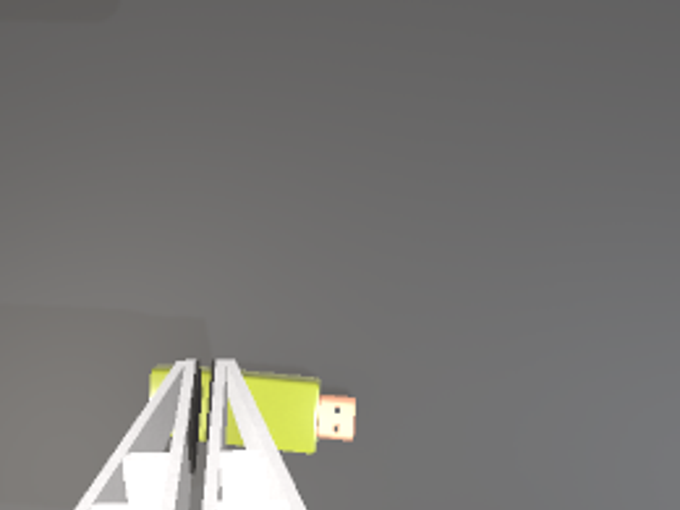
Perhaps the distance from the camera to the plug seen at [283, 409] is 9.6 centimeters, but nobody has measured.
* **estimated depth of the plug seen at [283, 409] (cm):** 13.4
